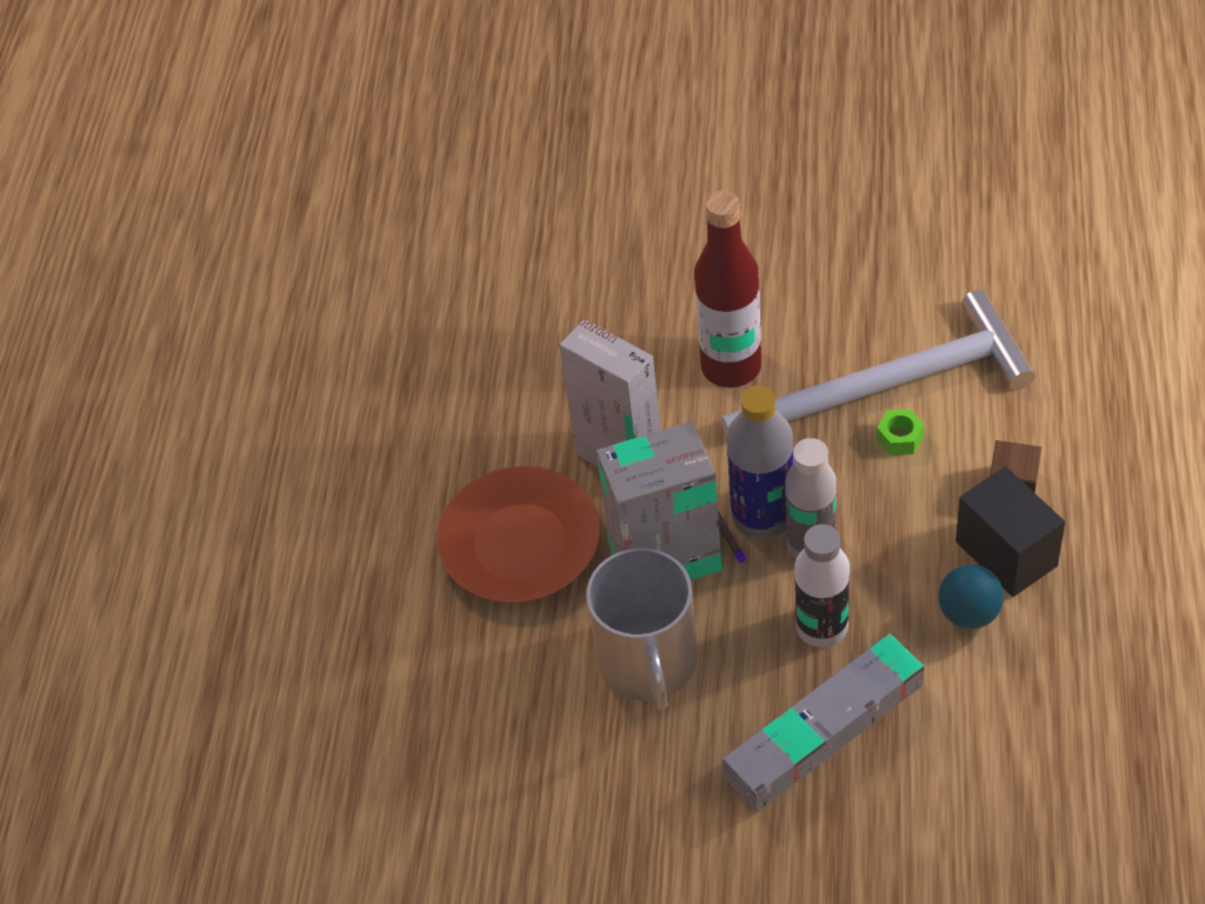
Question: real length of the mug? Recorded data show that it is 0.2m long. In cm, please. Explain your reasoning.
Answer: Physical size = 20.0 cm (from the question)
No estimate is needed, so the answer is 20.0 cm.
